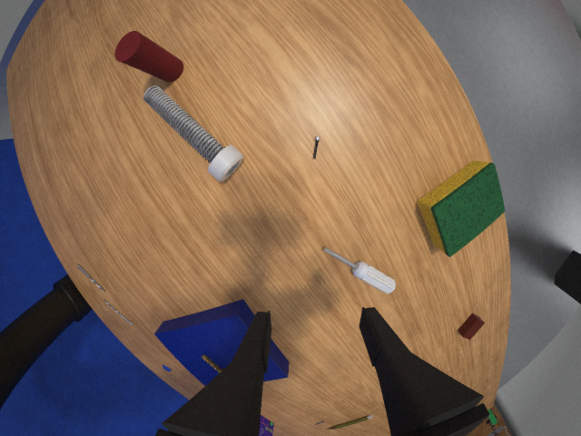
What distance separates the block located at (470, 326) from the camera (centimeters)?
23.3 cm

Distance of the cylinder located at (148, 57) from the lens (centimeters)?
12.2 cm

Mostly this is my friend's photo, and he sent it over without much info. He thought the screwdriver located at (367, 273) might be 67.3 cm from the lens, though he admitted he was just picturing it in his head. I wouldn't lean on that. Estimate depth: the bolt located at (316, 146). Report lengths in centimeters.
19.1 cm

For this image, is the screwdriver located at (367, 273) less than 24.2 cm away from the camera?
Yes

